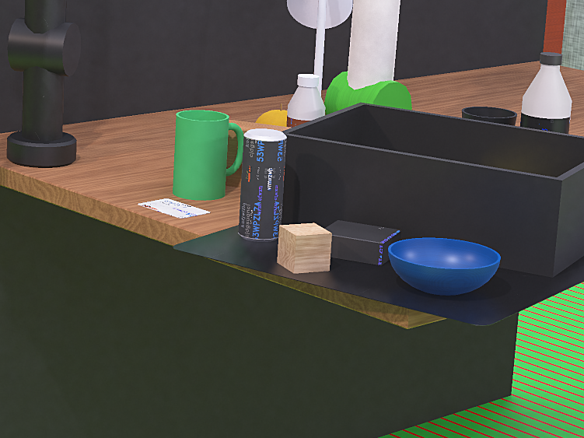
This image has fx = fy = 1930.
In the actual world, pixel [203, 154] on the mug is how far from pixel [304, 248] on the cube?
Approximately 0.35m.
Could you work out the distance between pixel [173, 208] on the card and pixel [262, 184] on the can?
Approximately 0.2m.
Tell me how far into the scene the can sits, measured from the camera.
Approximately 2.38m.
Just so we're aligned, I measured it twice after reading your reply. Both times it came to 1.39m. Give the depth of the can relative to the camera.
1.39m.
